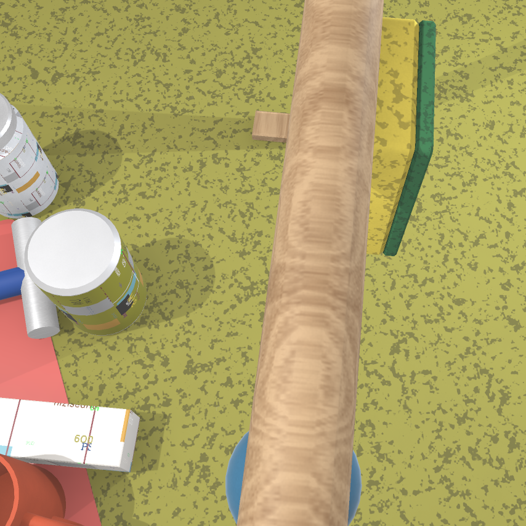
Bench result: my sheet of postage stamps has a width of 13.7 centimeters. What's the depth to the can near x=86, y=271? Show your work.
Actual span ≈ 7.2 cm
Endpoints: (54, 304), (121, 239)
Span in pixels = √((121 − 54)² + (304 − 239)²) = 93 px
Focal length ≈ 670 px
Depth = focal length × actual span ÷ span in pixels = 670 × 7.2 ÷ 93 = 51.9 cm
